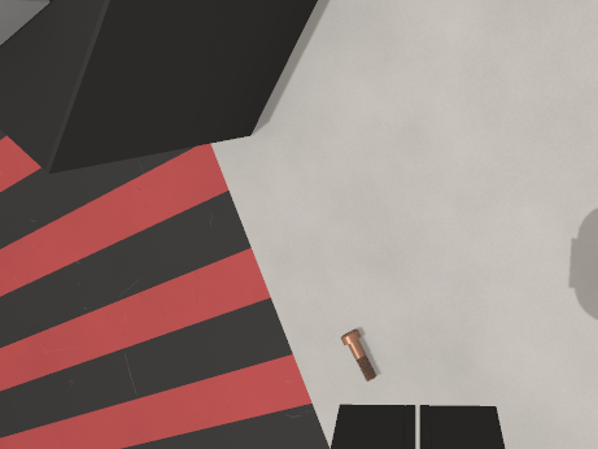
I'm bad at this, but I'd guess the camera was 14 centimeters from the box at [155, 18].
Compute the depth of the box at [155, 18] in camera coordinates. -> 19.4 centimeters
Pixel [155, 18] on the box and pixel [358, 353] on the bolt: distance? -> 14.7 centimeters
